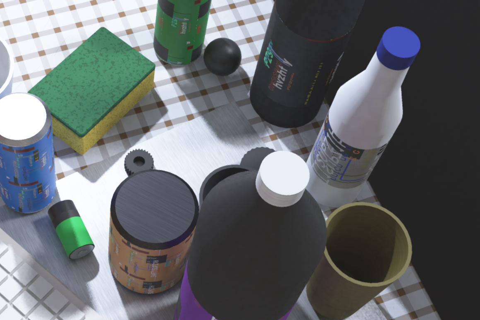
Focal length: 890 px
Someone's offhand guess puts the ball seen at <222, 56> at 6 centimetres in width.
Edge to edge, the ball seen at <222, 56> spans 3.8 centimetres.
